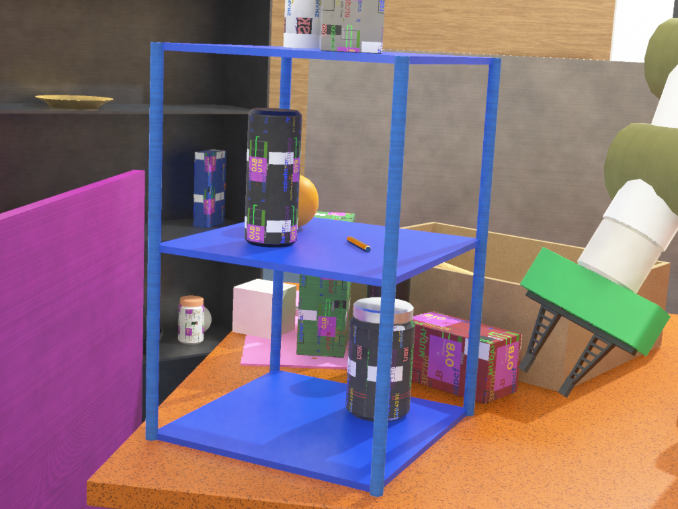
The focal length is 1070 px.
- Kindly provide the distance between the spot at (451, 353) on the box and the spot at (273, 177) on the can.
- 13.7 in.
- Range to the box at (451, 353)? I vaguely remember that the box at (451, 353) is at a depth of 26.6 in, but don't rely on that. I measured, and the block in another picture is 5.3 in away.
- 49.3 in.
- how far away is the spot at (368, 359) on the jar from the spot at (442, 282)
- 11 in.
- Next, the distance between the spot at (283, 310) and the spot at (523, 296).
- 13.5 in.
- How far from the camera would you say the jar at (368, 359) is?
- 44.3 in.
